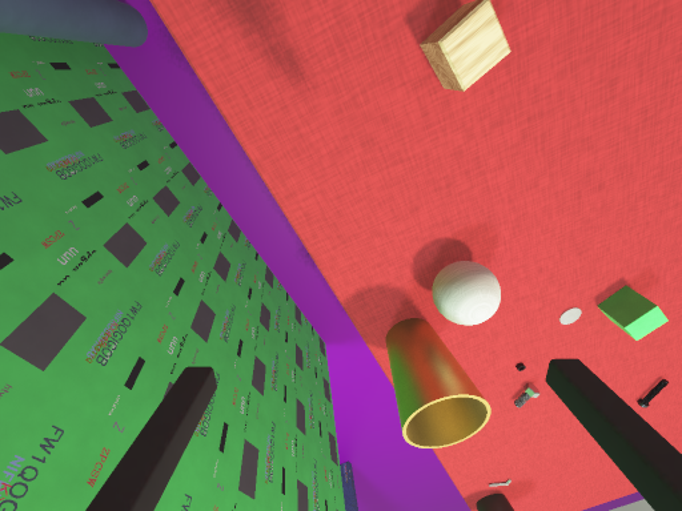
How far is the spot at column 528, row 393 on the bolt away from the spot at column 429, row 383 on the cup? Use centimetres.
24.7 cm
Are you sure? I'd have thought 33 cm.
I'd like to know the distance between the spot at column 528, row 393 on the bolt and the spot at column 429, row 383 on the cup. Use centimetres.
24.7 cm
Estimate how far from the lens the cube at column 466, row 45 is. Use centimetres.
17.7 cm
